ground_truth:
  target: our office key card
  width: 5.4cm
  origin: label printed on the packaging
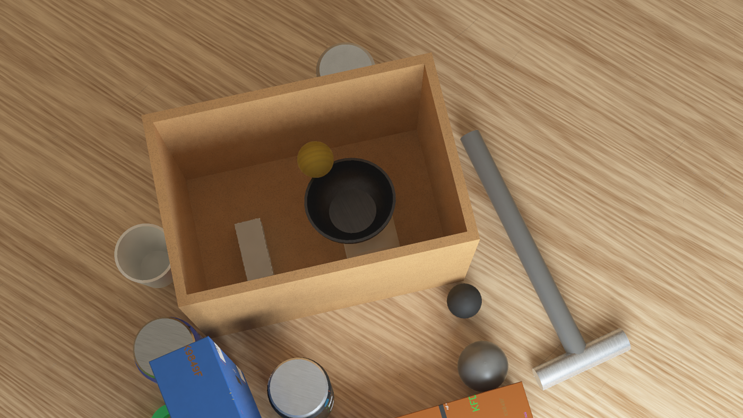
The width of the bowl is 10cm.
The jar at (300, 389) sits 122cm from the camera.
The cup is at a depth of 138cm.
